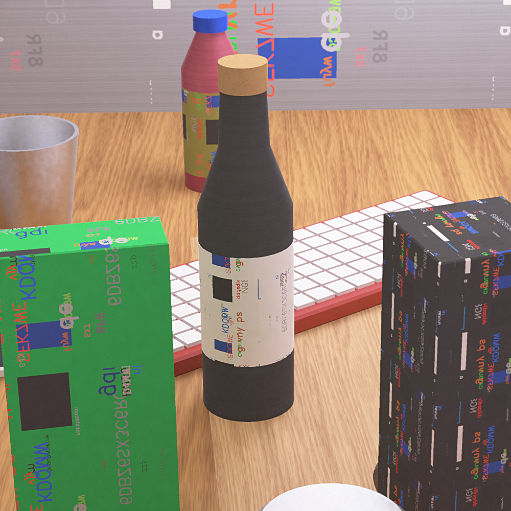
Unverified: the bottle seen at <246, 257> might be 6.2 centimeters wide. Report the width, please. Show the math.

Depth ≈ 95.0 cm
Endpoints: (198, 238), (292, 237)
Size in the image = √((292 − 198)² + (238 − 237)²) = 94 px
Focal length ≈ 1530 px
Real size = depth × size in the image ÷ focal length = 95.0 × 94 ÷ 1530 = 5.8 cm
